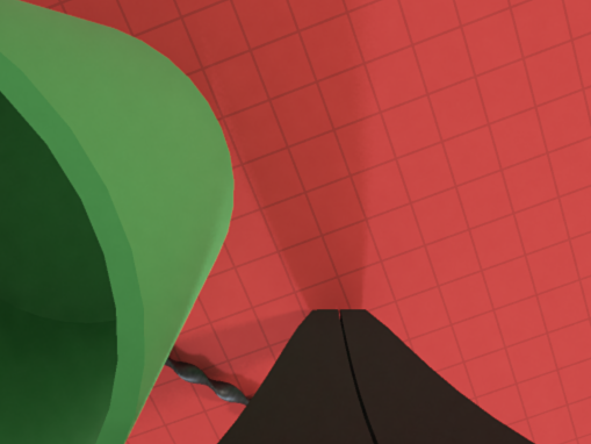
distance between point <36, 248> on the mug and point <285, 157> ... 0.066 m
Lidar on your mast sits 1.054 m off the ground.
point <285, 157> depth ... 0.134 m
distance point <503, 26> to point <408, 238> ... 0.057 m
